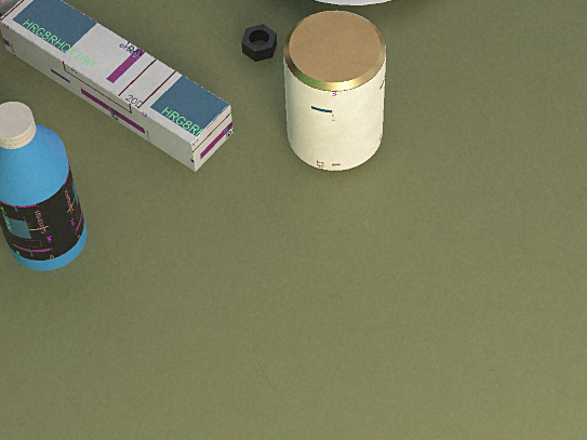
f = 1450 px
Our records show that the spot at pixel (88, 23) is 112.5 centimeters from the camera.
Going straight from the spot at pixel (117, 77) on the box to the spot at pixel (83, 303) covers 17.8 centimeters.
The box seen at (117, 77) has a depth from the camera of 109.6 centimeters.
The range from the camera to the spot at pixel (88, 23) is 112.5 centimeters.
